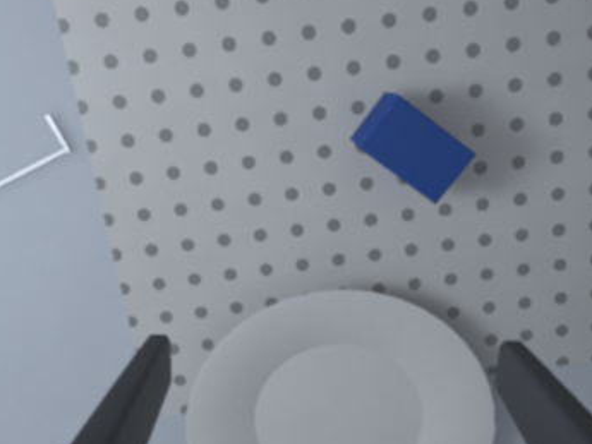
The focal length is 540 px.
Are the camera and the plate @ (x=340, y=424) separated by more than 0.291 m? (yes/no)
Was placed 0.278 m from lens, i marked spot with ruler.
No
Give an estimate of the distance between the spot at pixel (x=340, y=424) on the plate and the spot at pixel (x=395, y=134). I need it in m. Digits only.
0.154
